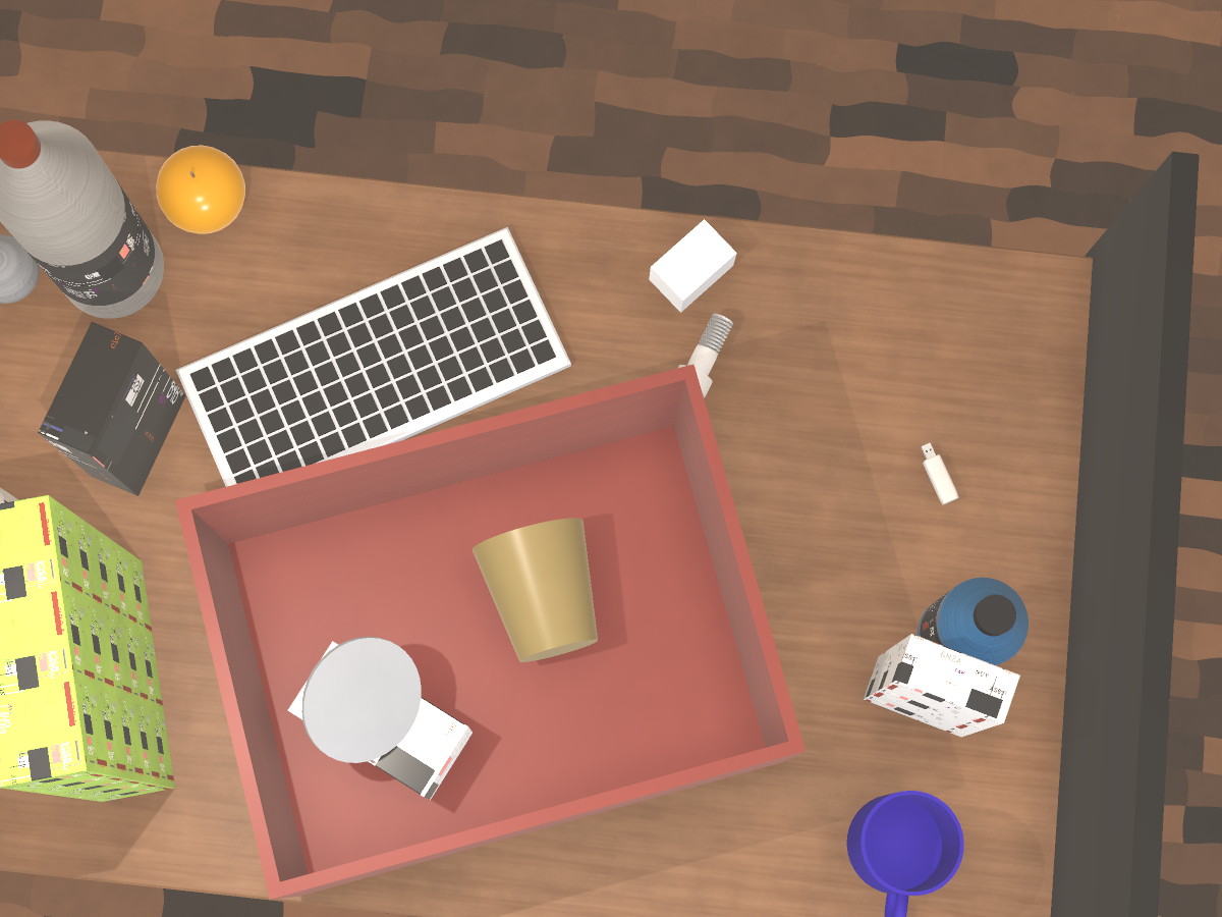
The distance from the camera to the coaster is 156 cm.
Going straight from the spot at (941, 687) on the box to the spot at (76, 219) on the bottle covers 72 cm.
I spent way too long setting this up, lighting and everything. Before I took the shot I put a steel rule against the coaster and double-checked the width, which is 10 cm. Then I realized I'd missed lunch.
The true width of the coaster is 10 cm.
